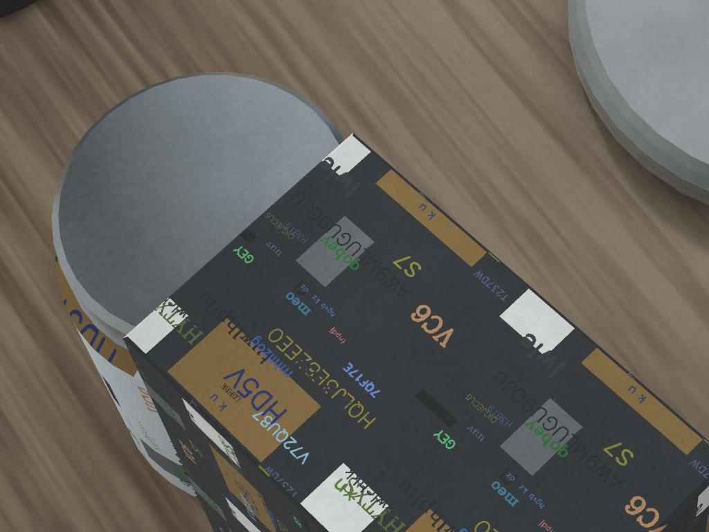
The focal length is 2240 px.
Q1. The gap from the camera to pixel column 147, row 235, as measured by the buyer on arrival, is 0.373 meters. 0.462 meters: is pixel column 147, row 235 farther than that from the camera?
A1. no

